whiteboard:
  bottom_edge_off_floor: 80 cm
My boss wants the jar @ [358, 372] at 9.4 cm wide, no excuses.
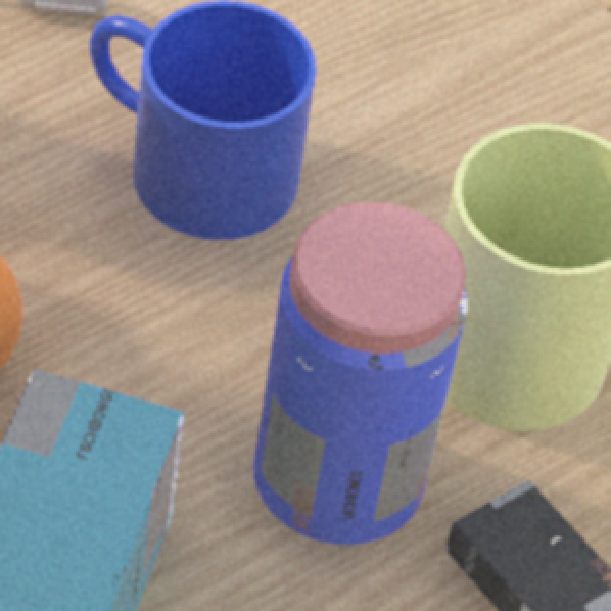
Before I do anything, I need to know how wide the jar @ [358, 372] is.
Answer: 7.3 cm.
